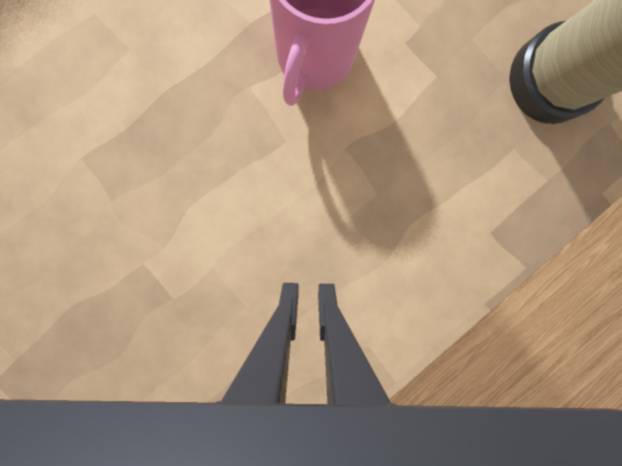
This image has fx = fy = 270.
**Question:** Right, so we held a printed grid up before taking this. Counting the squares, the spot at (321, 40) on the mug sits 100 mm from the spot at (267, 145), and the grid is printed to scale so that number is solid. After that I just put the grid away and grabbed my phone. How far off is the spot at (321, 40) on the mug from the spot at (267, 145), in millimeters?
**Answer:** 100 mm

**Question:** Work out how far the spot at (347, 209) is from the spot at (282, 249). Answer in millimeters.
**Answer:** Approximately 75 mm

